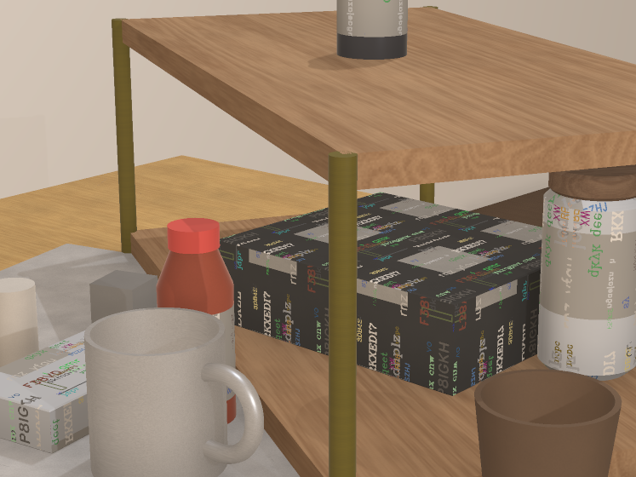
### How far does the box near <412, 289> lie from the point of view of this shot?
80.6 centimeters

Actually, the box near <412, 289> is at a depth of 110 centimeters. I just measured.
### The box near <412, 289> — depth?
110 centimeters

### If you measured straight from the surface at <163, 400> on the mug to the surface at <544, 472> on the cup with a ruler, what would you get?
28.8 centimeters

